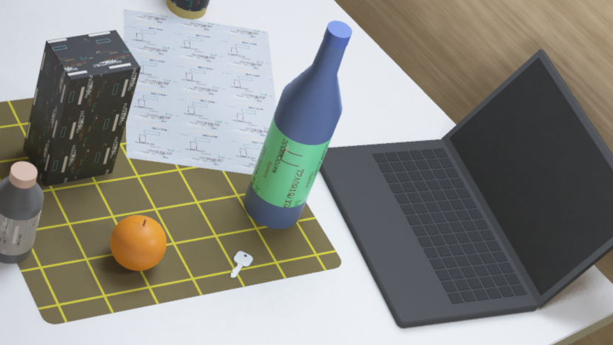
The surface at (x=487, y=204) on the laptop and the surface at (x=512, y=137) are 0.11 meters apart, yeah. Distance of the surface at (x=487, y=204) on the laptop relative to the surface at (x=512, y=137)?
0.11 meters
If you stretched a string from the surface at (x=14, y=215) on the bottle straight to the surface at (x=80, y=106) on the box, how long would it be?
around 0.19 meters
